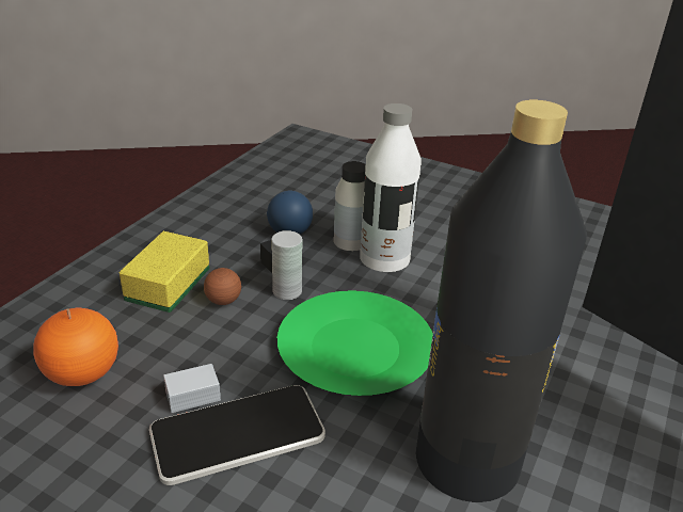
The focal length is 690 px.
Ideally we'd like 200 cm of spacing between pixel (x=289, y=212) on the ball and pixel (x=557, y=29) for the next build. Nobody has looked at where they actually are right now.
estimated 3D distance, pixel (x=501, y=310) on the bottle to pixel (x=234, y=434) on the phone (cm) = 27
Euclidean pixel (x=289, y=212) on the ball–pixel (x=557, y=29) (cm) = 276
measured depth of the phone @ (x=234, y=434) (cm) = 58
